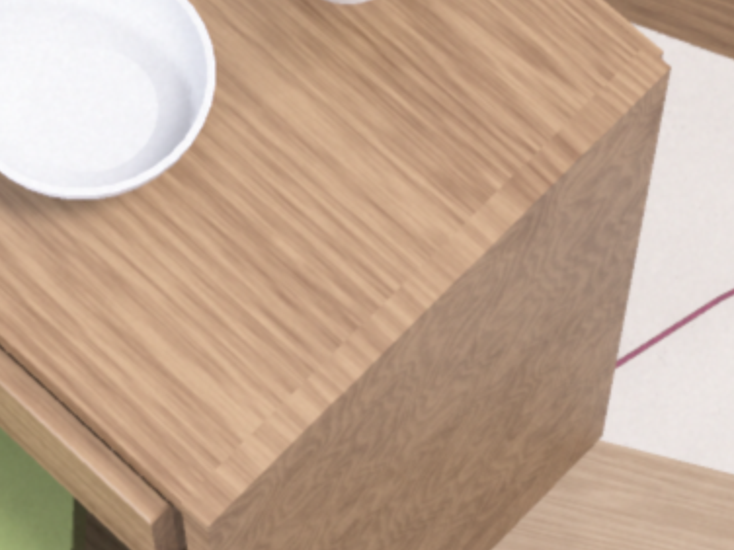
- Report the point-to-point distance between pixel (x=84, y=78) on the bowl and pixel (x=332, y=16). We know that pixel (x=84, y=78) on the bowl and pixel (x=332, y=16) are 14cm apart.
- 14cm
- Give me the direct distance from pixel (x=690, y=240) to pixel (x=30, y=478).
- about 71cm
